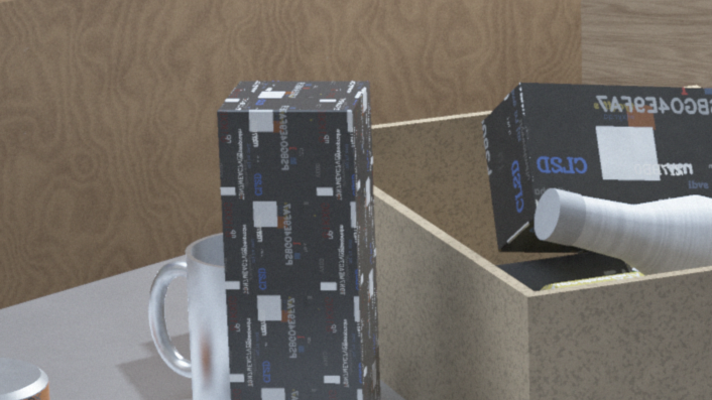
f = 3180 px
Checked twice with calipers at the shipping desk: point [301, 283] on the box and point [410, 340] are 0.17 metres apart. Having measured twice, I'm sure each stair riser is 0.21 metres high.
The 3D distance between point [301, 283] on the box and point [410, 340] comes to 0.17 metres.
